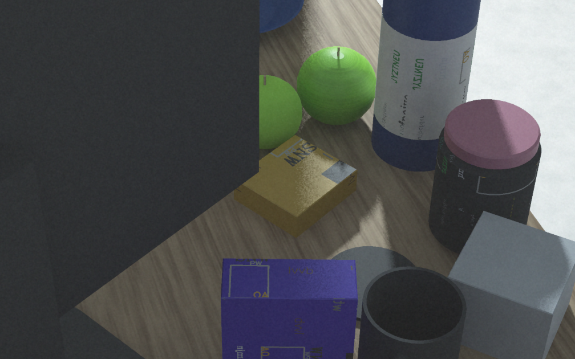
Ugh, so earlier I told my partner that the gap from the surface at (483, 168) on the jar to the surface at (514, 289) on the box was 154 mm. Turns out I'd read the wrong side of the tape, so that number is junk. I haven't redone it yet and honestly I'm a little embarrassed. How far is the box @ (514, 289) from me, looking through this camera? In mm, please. roughly 946 mm
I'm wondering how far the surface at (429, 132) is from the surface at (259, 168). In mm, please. roughly 164 mm
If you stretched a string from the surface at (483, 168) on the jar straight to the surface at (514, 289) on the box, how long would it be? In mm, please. roughly 112 mm
